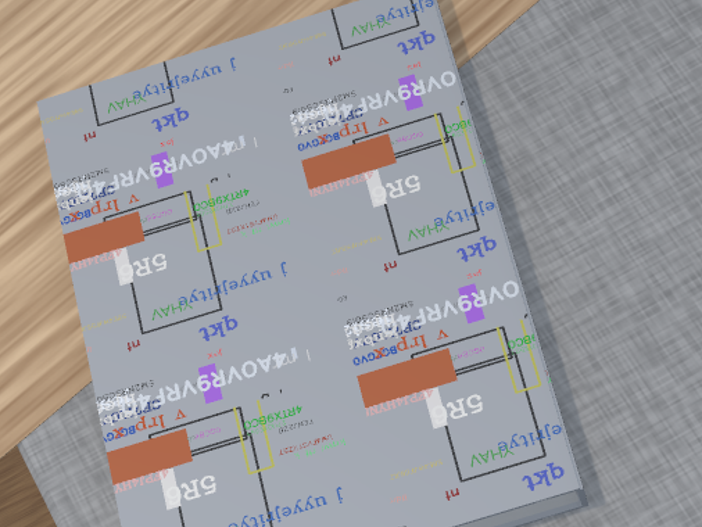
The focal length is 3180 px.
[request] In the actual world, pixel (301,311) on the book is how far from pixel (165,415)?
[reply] 2.2 inches.
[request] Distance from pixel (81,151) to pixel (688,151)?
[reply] 8 inches.
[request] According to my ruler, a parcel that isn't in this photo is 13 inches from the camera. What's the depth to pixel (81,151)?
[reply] 42.1 inches.
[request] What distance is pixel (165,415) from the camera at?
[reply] 39.6 inches.
